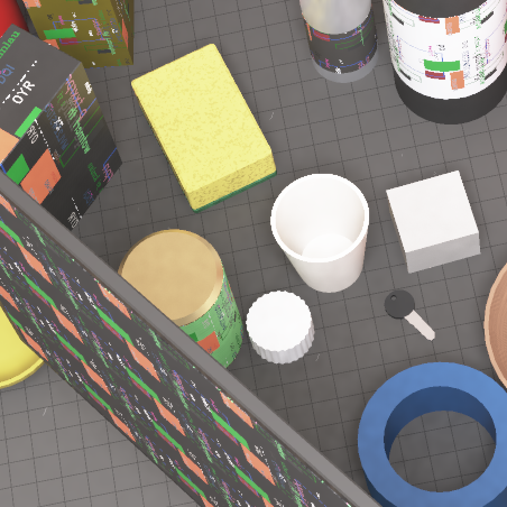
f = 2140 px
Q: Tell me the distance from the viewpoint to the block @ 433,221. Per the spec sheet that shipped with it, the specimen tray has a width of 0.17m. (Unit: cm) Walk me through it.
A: Physical size ≈ 5.5 cm
Edges: (396, 232), (471, 211)
Size in pixels = √((471 − 396)² + (232 − 211)²) = 78 px
Depth = focal length × physical size / size in pixels = 2140 × 5.5 / 78 = 150.9 cm
